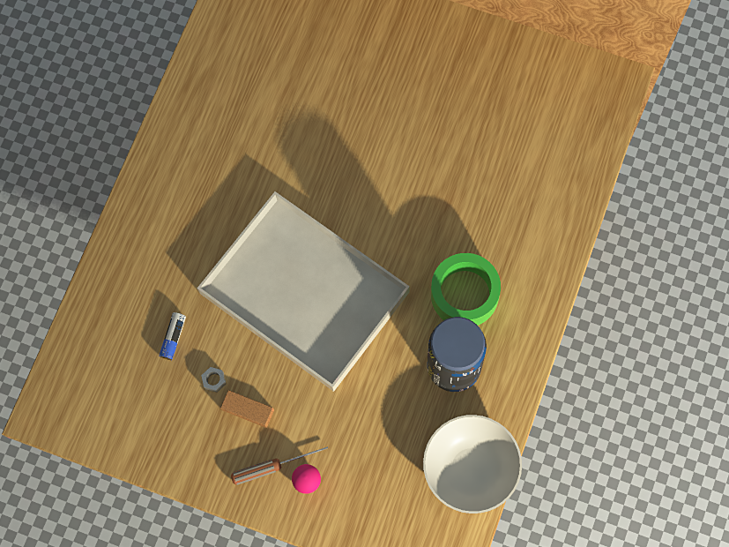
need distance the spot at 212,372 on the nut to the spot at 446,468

around 0.38 m

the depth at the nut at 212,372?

around 1.98 m

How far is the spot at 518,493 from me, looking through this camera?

around 2.53 m

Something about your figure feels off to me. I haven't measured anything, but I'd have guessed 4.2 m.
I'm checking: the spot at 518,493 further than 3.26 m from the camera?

no

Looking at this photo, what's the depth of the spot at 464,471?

around 1.94 m

